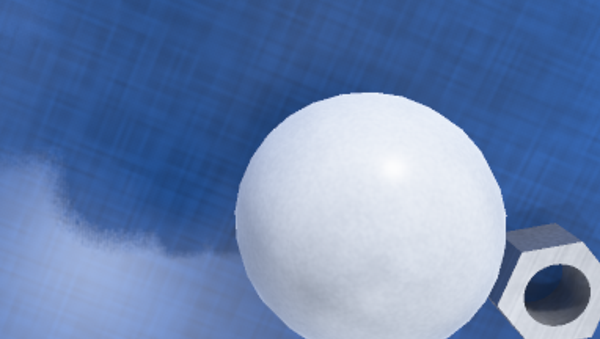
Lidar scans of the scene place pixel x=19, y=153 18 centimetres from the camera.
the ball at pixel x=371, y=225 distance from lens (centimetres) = 14.2
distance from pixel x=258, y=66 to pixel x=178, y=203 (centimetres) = 4
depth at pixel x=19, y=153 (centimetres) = 18
